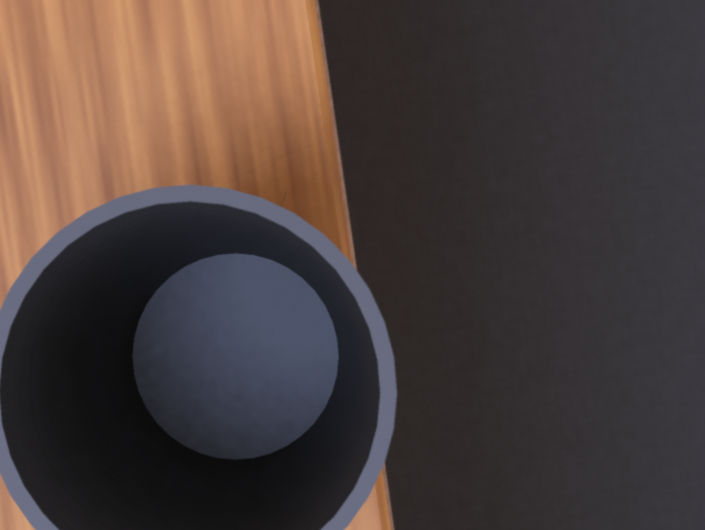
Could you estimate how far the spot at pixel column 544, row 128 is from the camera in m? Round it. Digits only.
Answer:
1.24
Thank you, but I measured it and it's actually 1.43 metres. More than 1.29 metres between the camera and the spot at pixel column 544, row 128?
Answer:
Yes
